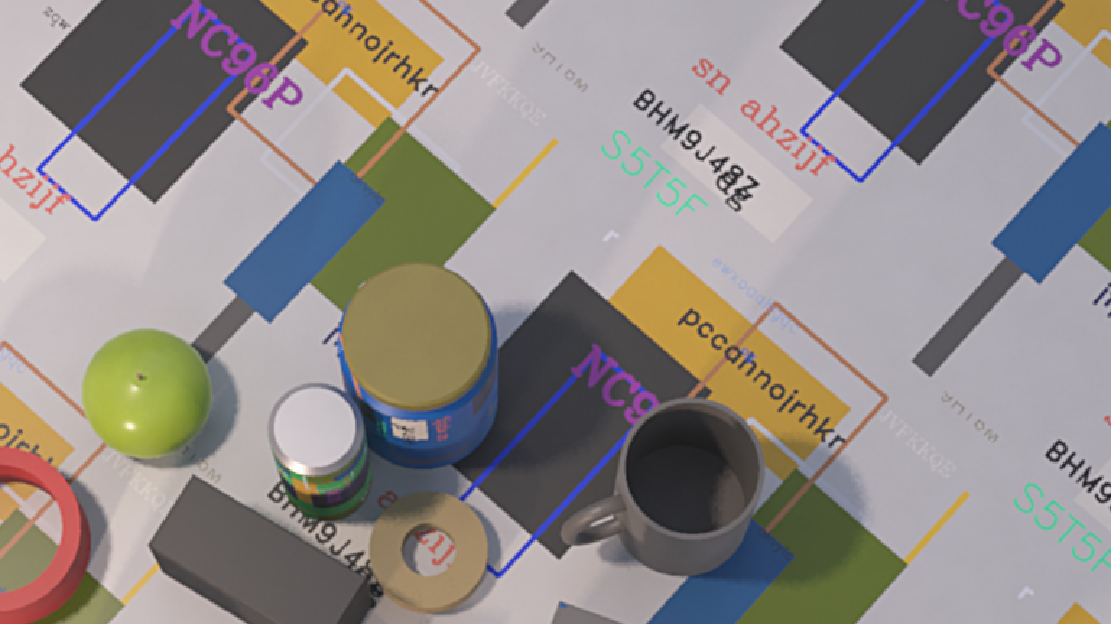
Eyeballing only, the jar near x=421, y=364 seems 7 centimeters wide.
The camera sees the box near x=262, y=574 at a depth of 177 centimeters.
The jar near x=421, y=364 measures 9 centimeters across.
